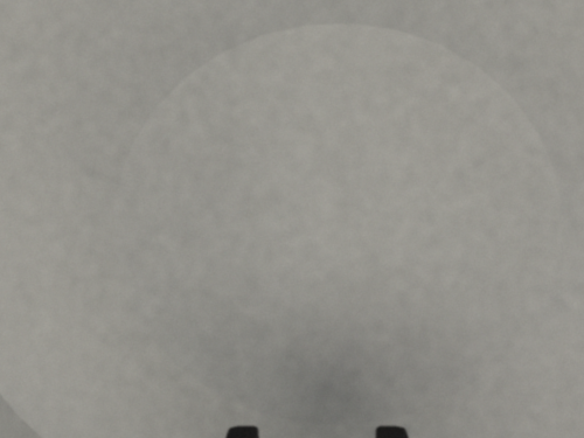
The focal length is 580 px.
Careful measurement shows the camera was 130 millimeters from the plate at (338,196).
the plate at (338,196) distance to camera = 130 millimeters
